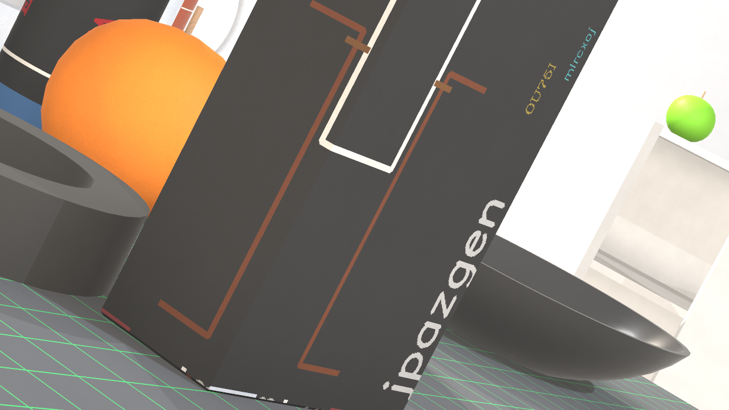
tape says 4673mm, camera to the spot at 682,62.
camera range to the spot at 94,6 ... 684mm
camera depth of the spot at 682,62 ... 4673mm
